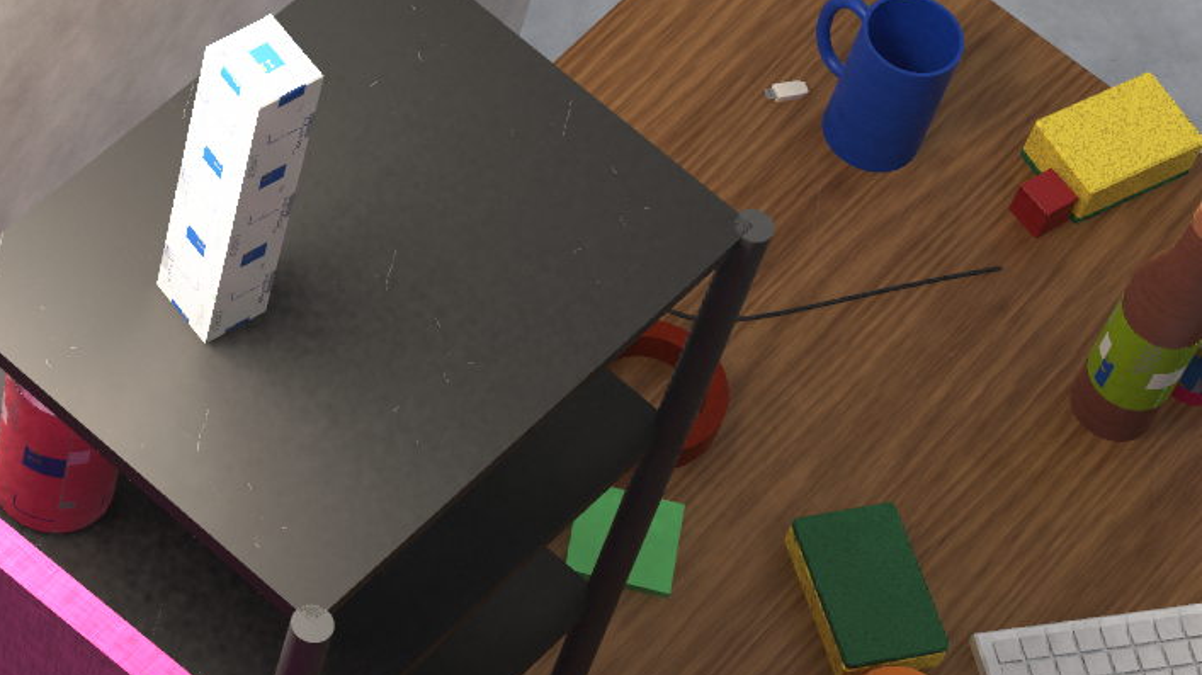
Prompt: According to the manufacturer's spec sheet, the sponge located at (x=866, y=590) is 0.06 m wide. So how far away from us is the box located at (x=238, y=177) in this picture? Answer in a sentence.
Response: The depth of the box located at (x=238, y=177) is 1.51 m.

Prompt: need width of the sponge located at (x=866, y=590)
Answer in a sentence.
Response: The sponge located at (x=866, y=590) measures 0.06 m across.

